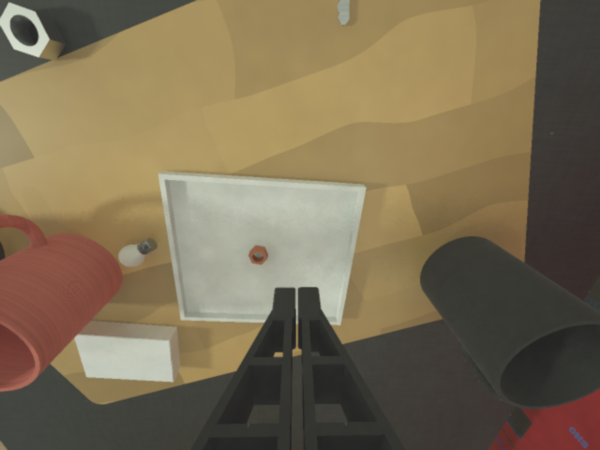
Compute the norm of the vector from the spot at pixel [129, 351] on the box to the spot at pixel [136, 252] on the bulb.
126 millimetres
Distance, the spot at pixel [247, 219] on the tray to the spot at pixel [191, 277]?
89 millimetres
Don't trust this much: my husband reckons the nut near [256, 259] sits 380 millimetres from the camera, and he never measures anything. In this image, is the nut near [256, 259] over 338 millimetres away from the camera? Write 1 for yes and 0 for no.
0
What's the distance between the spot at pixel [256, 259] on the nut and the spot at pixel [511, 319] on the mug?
203 millimetres
